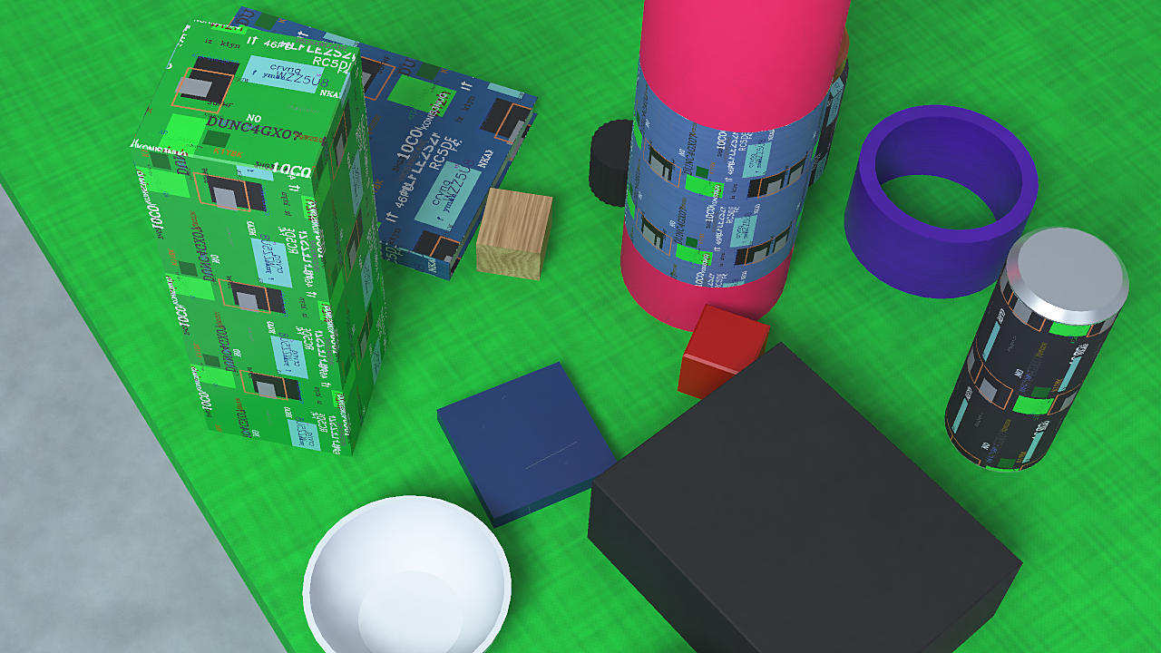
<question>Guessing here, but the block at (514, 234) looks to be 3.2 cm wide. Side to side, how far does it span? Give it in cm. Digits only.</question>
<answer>3.5</answer>
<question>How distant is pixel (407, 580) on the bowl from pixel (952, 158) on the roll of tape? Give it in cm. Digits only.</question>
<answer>37.7</answer>
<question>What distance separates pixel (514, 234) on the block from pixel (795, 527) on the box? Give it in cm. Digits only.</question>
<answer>22.5</answer>
